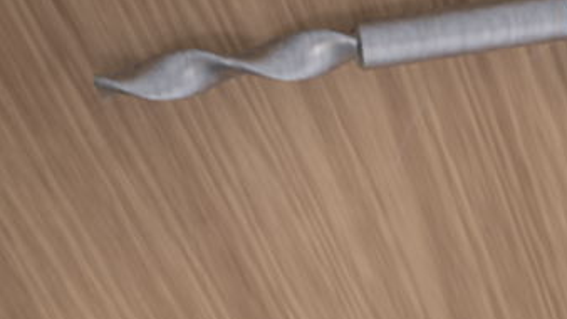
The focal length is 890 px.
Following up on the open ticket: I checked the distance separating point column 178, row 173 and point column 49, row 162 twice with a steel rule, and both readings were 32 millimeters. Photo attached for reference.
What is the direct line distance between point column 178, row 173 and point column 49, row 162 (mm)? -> 32
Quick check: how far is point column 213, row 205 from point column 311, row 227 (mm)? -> 26
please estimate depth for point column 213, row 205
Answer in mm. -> 226
